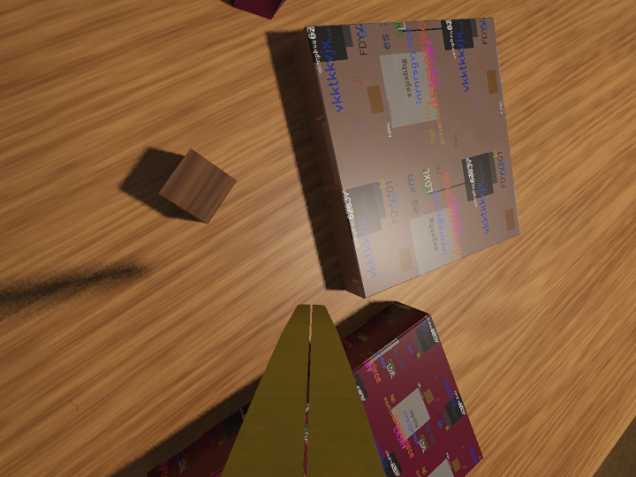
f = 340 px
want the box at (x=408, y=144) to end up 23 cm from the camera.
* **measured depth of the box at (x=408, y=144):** 21.7 cm.
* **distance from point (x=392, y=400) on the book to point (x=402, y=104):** 18.3 cm.
